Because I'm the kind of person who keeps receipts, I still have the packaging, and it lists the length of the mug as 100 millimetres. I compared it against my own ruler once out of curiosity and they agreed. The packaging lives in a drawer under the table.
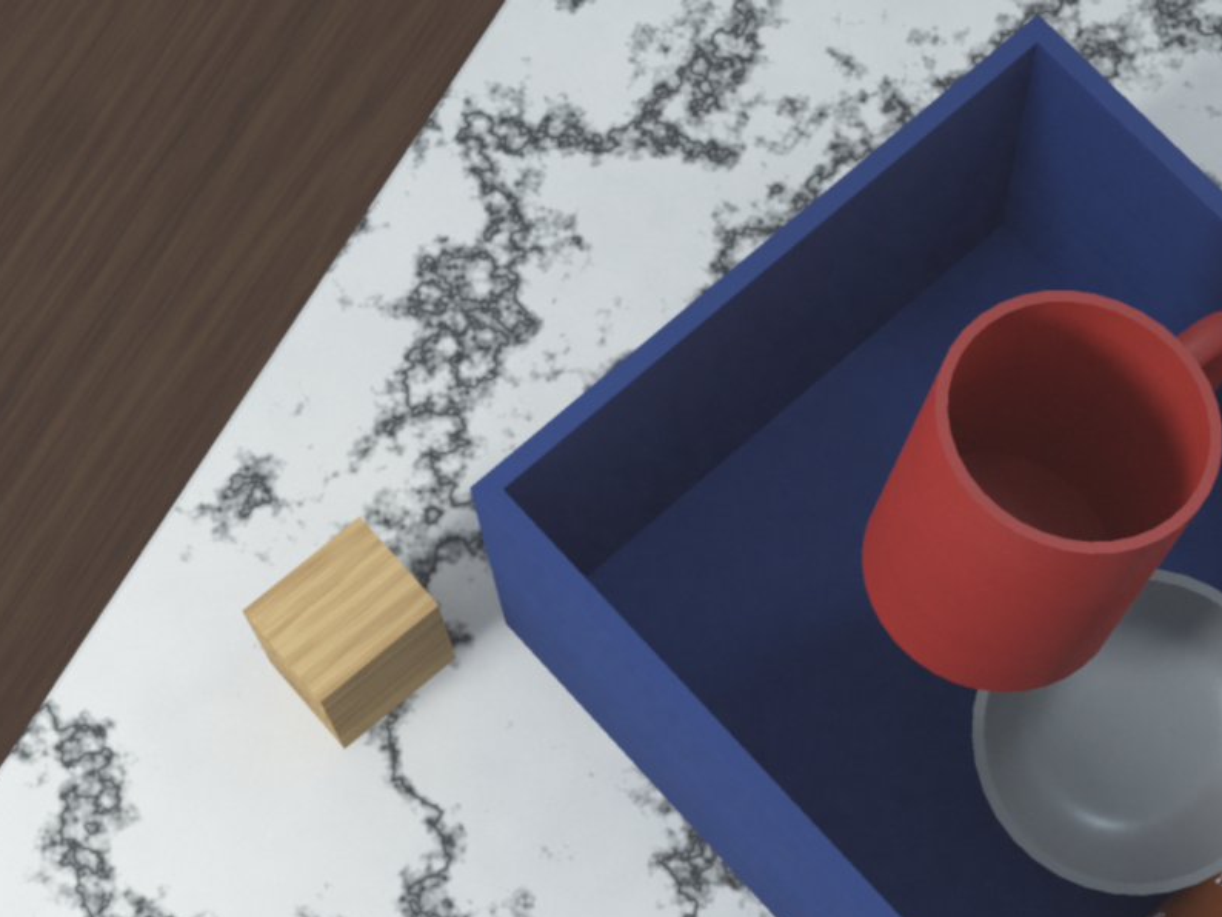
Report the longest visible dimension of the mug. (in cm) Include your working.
Actual size = 10.0 cm (given)
No estimate is needed, so the answer is 10.0 cm.
